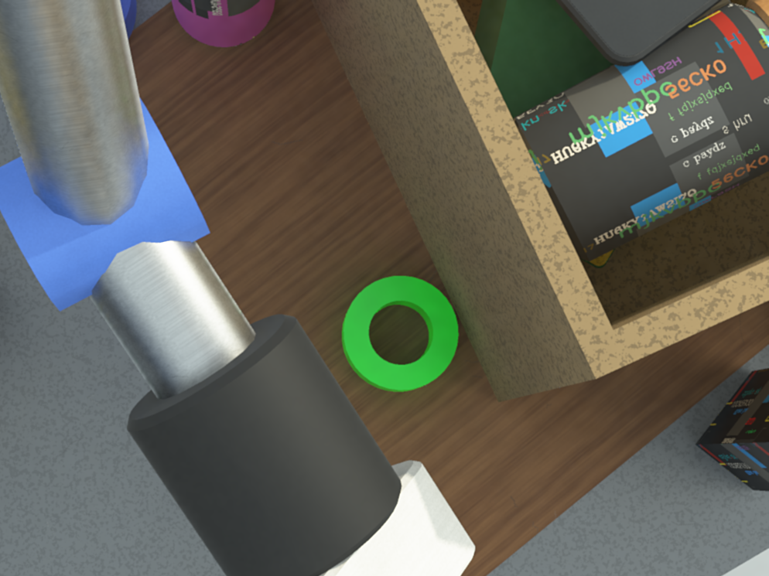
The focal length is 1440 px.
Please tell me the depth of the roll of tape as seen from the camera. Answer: roughly 713mm
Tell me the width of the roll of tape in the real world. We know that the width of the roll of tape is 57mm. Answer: 57mm
